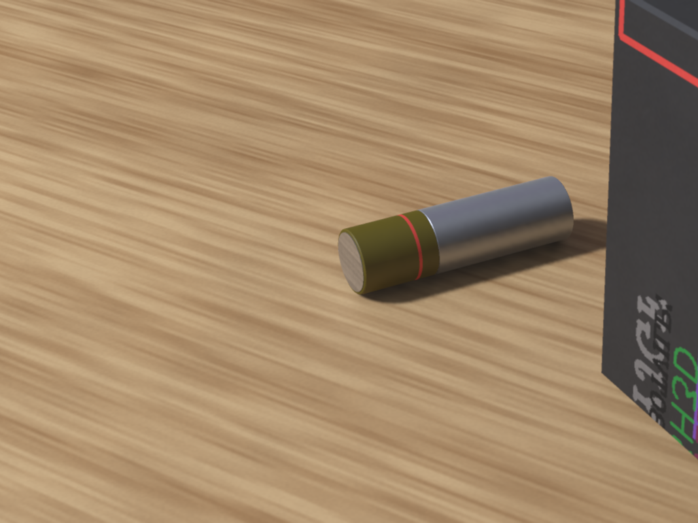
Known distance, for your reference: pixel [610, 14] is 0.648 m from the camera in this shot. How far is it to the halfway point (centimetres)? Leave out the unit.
32.4

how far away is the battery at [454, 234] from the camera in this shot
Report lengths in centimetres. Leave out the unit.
48.2

